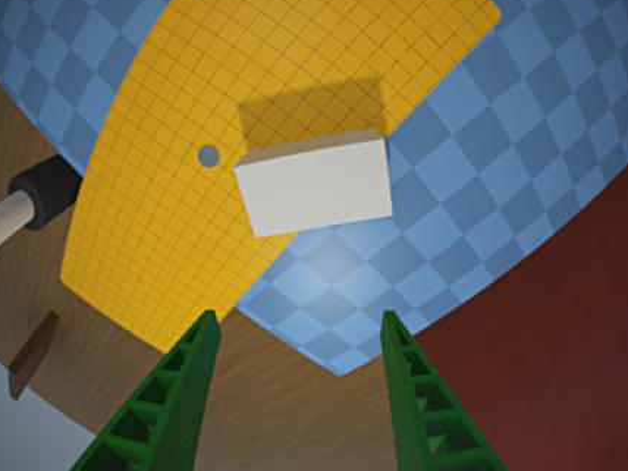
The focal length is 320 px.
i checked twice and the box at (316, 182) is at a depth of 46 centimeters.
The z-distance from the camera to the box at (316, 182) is 46 centimeters.
